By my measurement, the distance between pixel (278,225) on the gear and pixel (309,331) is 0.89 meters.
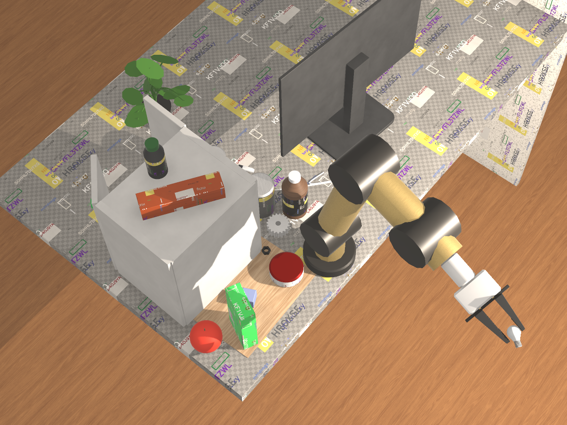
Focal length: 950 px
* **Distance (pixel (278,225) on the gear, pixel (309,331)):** 0.89 meters
